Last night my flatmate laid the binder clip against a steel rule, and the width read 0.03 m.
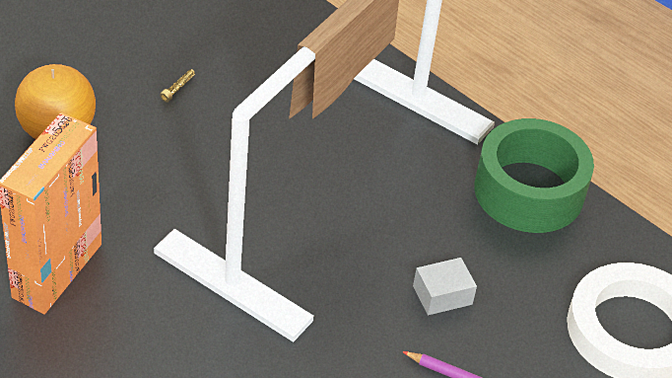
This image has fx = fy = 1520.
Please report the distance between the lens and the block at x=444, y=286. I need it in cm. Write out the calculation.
Physical span ≈ 5.1 cm
Edges: (416, 292), (472, 279)
Span in pixels = sqrt((472 - 416)^2 + (292 - 279)^2) = 57 px
Distance = focal length * physical span / span in pixels = 1520 * 5.1 / 57 = 136.0 cm
